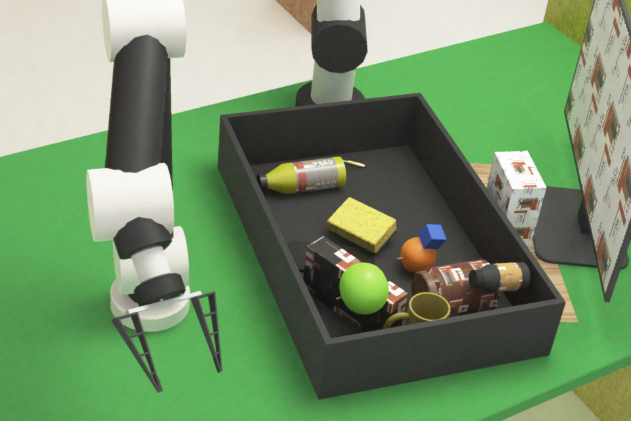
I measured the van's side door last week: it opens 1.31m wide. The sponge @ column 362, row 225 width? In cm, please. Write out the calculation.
Depth: about 209.1 cm
Opposite edges: (353, 243), (370, 208)
Size in the image = sqrt((370 - 353)^2 + (243 - 208)^2) = 39 px
Focal length: about 1190 px
Actual size = depth * size in the image / focal length = 209.1 * 39 / 1190 = 6.9 cm
